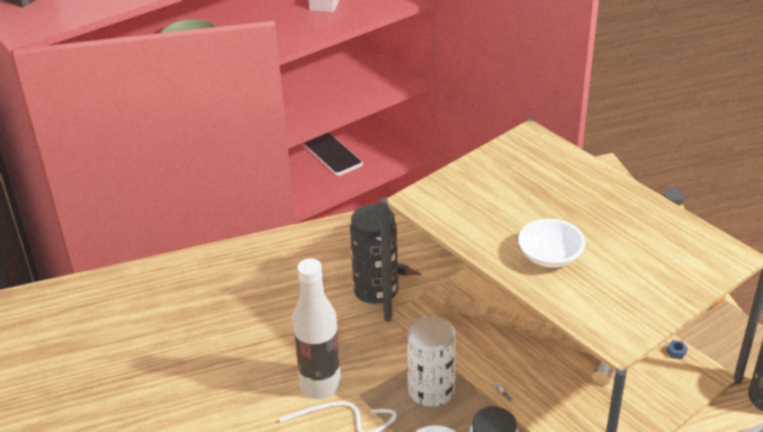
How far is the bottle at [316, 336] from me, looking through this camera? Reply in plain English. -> 1.5 m from the camera.
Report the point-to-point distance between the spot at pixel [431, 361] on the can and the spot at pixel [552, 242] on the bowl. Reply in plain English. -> The distance is about 0.23 m.
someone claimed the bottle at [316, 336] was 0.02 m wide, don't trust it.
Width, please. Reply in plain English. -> Somewhere near 0.06 m.
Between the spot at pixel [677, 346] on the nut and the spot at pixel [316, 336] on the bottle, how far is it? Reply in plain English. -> That's roughly 0.54 m.
